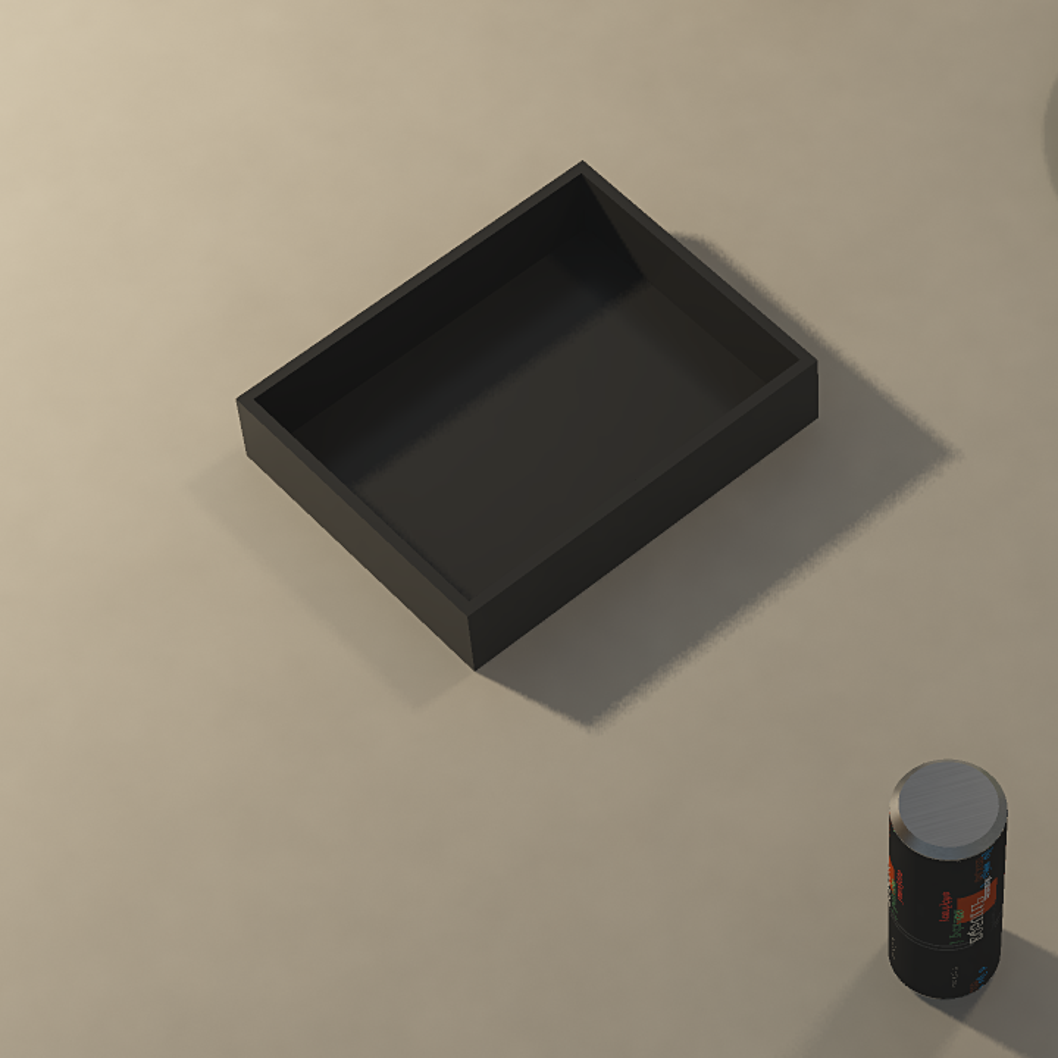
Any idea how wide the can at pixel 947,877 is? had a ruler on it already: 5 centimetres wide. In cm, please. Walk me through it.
Actual size ≈ 5.0 cm (as stated)
No estimate is needed, so the answer is 5.0 cm.
